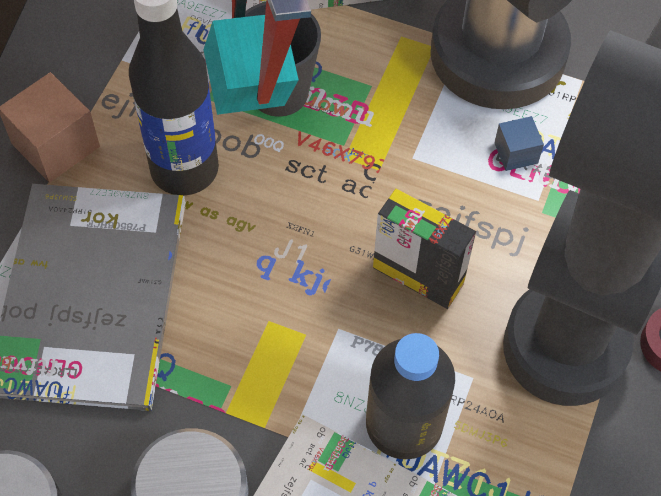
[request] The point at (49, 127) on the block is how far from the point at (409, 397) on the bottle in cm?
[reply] 39 cm
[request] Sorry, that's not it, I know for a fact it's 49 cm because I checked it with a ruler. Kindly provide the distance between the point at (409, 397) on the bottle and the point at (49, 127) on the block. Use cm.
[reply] 49 cm
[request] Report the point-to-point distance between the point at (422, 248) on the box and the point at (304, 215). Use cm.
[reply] 17.5 cm
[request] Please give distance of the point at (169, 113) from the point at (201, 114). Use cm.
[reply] 3.9 cm
